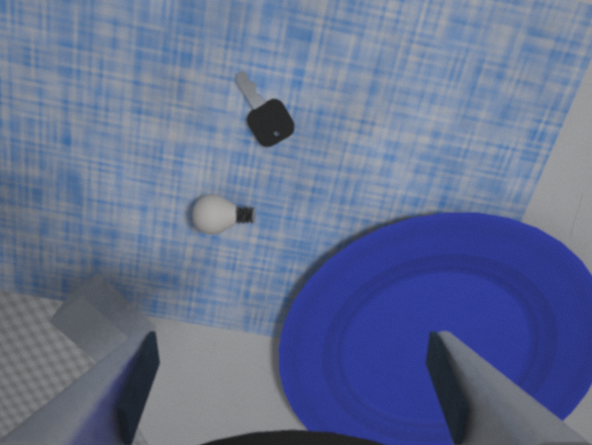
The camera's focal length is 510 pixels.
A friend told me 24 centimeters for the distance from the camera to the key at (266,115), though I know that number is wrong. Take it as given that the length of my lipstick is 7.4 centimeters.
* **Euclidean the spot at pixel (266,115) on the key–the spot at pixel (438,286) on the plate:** 17.1 centimeters
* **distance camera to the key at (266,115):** 31.1 centimeters
